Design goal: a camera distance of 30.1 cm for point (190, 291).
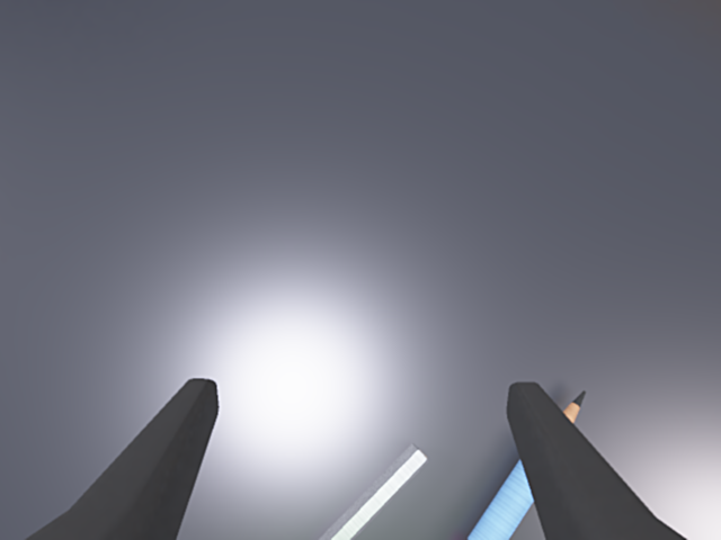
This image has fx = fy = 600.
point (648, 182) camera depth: 27.9 cm.
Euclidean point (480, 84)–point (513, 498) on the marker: 17.9 cm.
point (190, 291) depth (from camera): 24.3 cm.
